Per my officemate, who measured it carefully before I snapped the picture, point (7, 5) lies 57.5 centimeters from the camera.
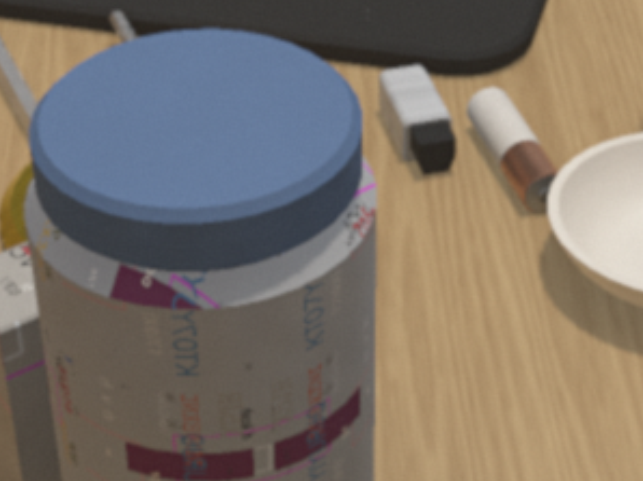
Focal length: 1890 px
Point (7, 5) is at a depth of 57.5 centimeters.
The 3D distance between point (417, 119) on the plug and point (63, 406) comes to 20.1 centimeters.
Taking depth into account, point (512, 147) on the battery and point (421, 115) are 2.7 centimeters apart.
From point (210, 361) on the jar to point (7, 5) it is 29.3 centimeters.
